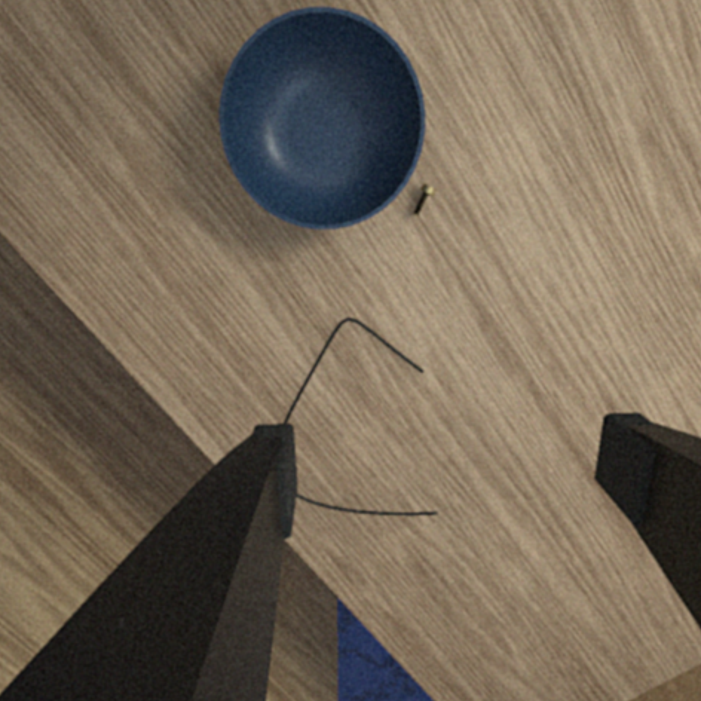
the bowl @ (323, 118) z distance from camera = 349 millimeters
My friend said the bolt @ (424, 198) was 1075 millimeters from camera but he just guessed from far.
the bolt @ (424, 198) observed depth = 366 millimeters
